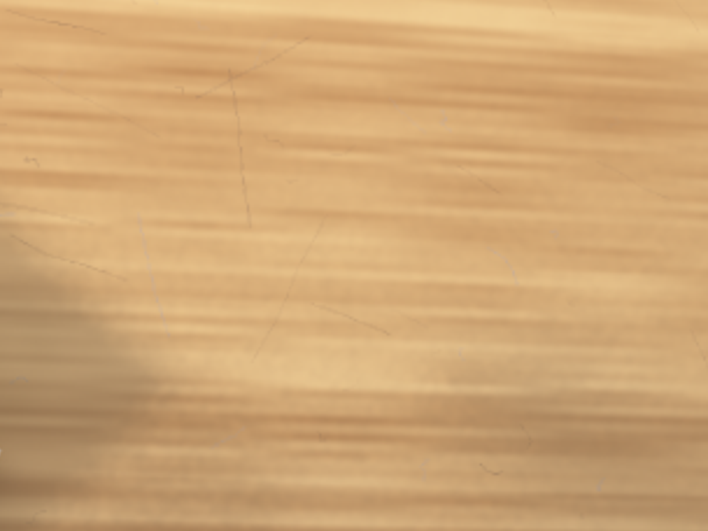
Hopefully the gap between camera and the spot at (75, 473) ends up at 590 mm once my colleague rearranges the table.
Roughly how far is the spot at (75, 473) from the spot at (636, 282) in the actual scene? 116 mm
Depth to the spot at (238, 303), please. 254 mm
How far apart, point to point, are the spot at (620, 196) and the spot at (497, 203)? 25 mm
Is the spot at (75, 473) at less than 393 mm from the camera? yes
